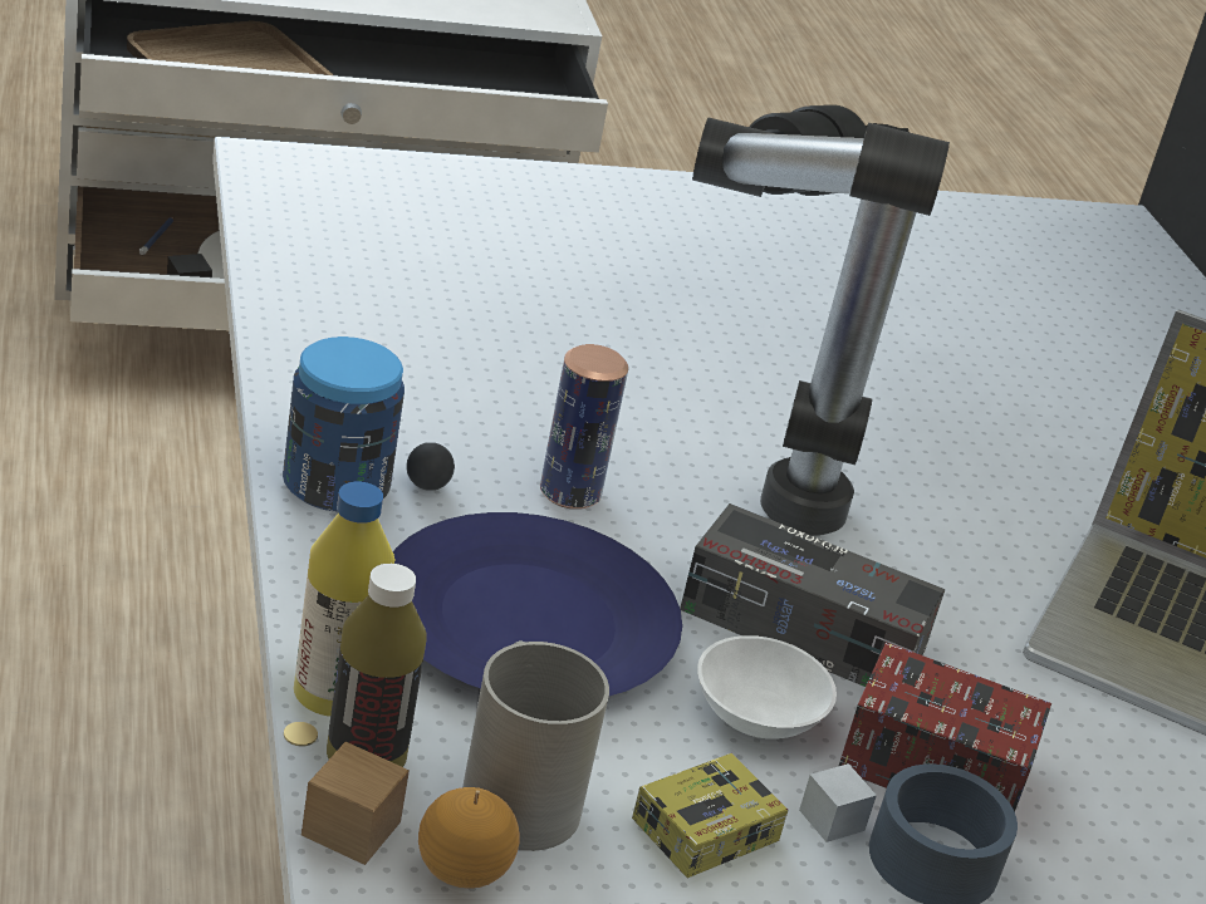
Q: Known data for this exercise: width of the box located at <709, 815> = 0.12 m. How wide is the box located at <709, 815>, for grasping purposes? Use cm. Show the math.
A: Physical span ≈ 12.0 cm (given)
No estimate is needed, so the answer is 12.0 cm.
